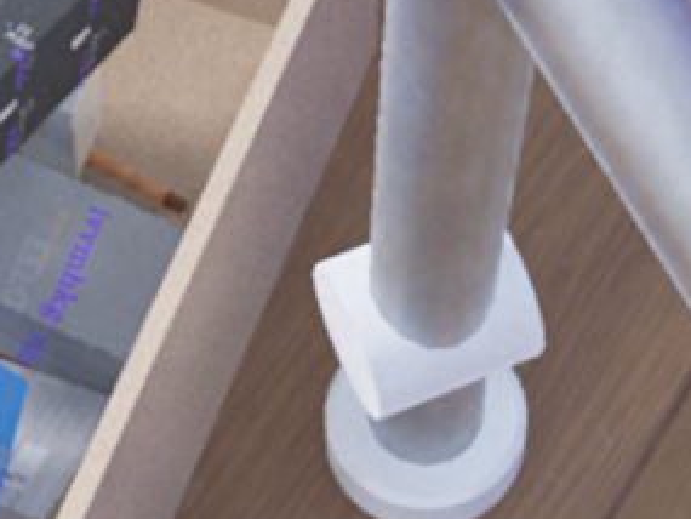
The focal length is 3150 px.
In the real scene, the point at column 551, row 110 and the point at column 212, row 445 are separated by 0.24 m, point to point.
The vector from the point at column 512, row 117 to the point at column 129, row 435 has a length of 0.28 m.
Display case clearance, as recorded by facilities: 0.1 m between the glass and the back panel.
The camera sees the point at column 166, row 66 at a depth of 1.58 m.
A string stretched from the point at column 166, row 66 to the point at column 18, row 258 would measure 0.2 m.
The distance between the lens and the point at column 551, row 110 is 1.57 m.
